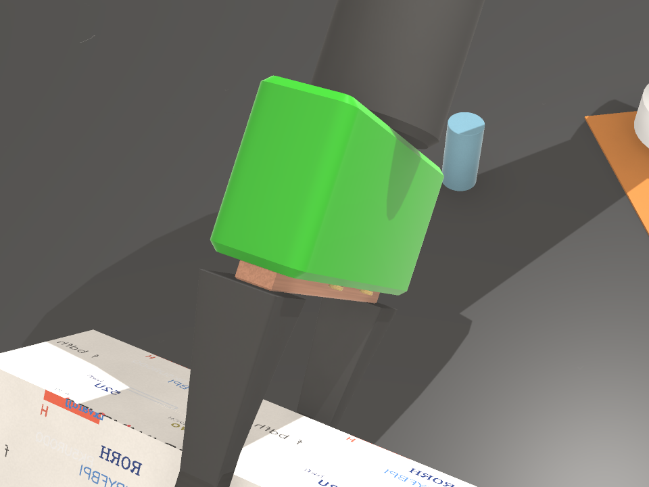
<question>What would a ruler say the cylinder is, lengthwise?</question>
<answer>Roughly 58 mm at its longest.</answer>
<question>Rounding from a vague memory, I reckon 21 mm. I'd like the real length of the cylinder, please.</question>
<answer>Around 58 mm long.</answer>
